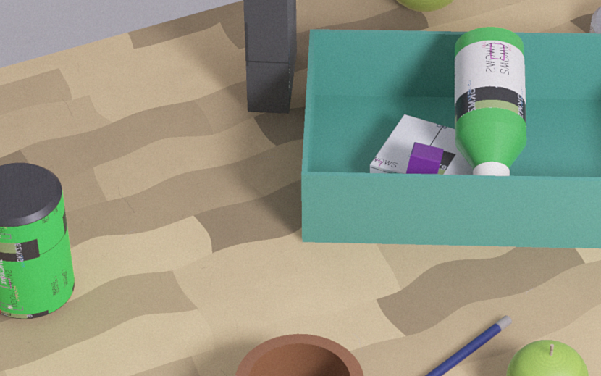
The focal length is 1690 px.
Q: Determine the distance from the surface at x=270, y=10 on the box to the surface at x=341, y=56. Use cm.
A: 10 cm
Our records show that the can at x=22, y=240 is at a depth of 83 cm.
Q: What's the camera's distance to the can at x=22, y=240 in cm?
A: 83 cm
